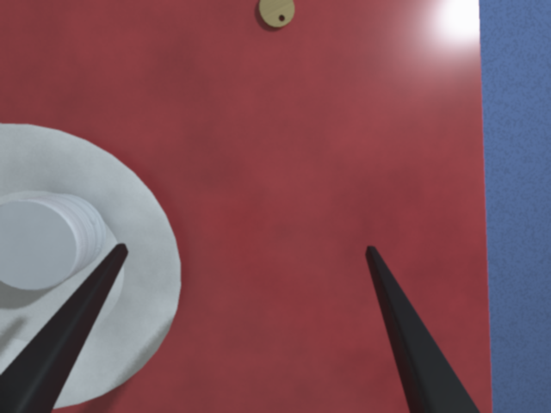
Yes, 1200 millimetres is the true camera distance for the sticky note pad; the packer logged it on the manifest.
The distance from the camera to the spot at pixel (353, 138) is 206 millimetres.
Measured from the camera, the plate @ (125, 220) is 189 millimetres away.
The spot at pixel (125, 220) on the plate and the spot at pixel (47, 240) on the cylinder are 41 millimetres apart.
